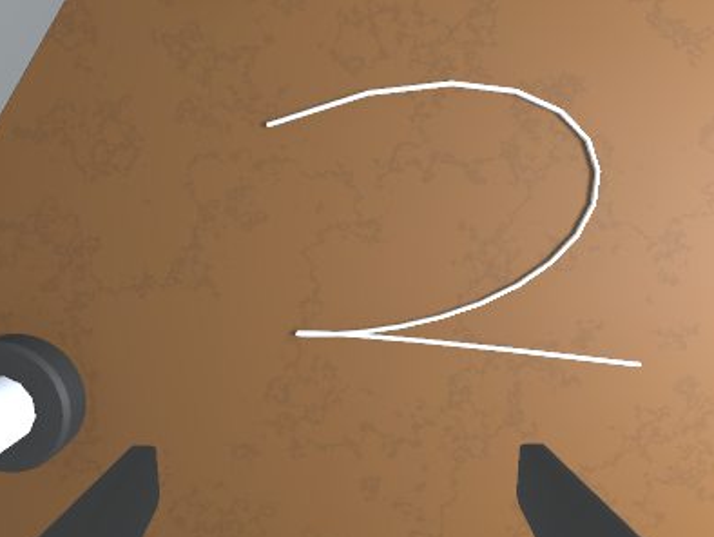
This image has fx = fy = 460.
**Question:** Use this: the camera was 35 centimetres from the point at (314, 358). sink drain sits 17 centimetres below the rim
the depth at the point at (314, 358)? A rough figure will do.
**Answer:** 35 centimetres from the camera.

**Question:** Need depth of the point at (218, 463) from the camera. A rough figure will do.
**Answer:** The depth is 36 centimetres.

